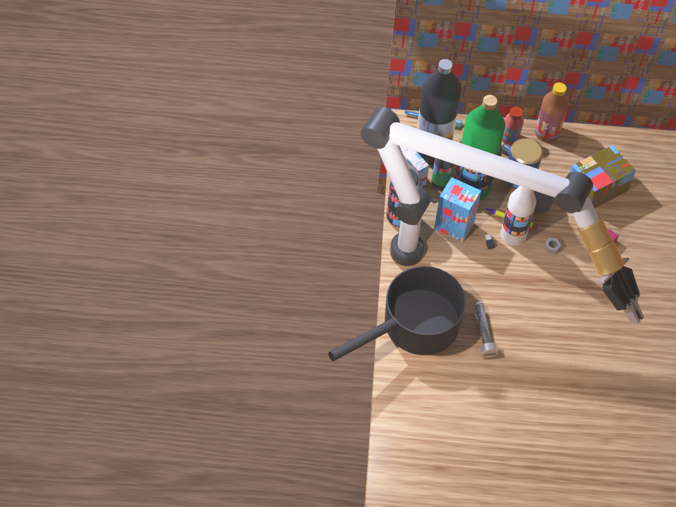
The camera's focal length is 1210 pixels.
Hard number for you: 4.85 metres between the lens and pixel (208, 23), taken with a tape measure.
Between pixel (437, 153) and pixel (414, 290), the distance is 0.48 metres.
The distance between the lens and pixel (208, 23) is 4.85 metres.
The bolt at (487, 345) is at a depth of 3.15 metres.
